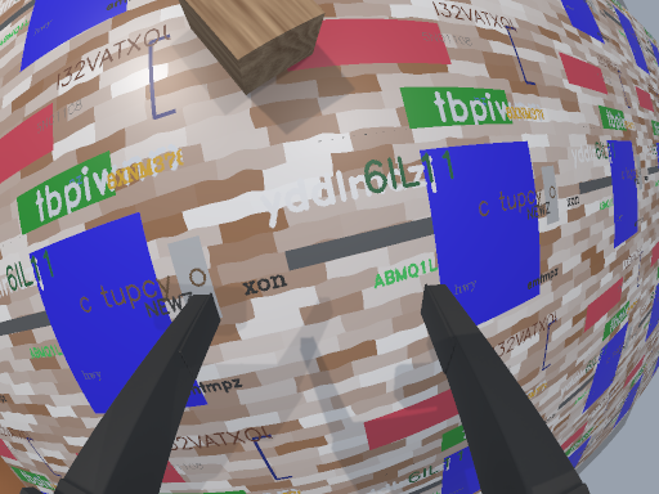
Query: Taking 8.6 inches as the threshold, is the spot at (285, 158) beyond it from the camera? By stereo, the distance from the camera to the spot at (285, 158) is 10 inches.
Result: yes
